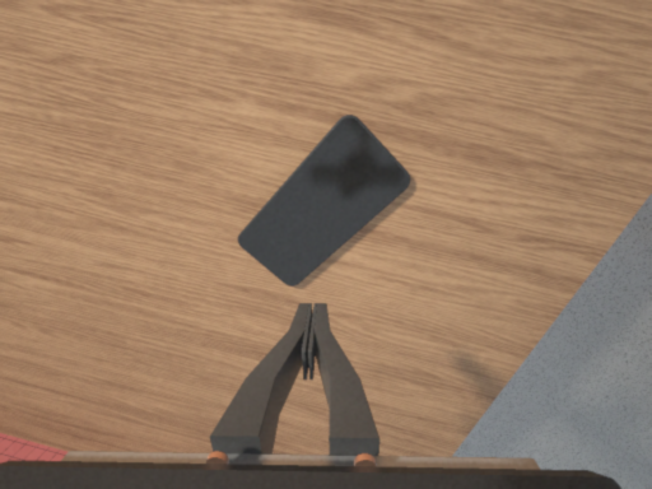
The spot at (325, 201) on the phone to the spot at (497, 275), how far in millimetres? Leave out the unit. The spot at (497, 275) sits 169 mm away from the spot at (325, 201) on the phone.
169
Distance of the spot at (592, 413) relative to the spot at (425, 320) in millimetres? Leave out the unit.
1456
